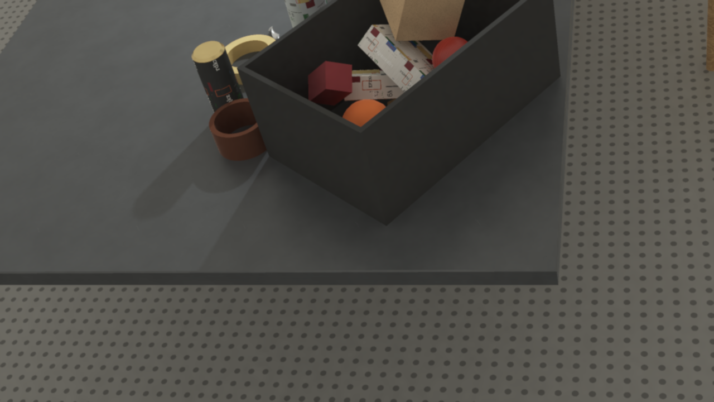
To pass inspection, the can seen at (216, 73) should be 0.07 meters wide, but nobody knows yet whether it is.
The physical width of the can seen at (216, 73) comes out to 0.05 meters.
